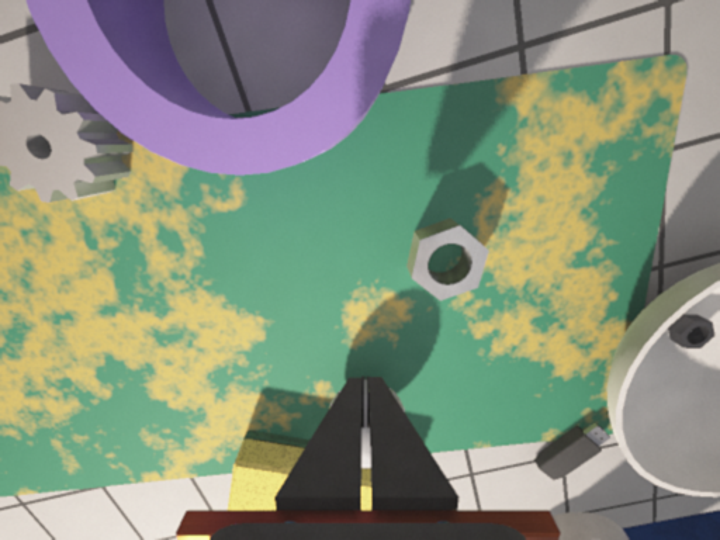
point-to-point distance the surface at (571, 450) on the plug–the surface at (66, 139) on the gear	30 cm
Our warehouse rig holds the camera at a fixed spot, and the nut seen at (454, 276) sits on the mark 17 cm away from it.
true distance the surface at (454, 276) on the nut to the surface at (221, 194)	12 cm
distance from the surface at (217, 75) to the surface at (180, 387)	17 cm
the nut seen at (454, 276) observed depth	17 cm
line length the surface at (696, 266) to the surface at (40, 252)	33 cm
